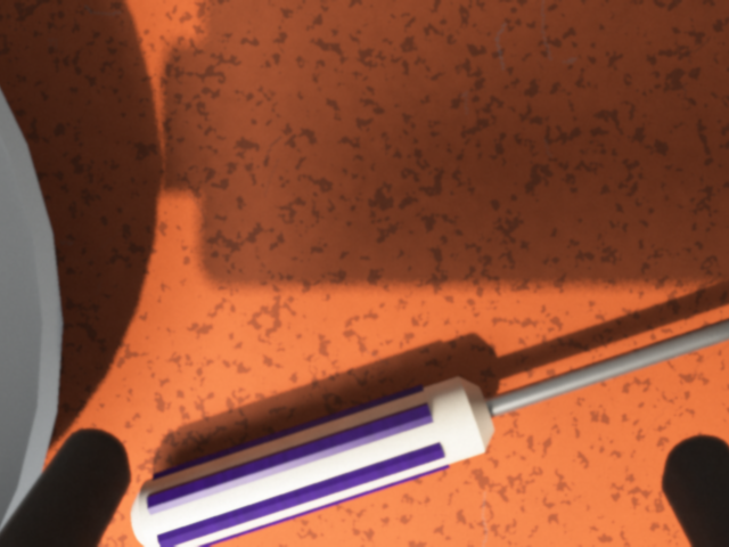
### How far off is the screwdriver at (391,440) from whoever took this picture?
~0.123 m

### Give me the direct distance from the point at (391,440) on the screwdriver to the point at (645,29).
~0.091 m

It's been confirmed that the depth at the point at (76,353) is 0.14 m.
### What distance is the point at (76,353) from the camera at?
0.14 m

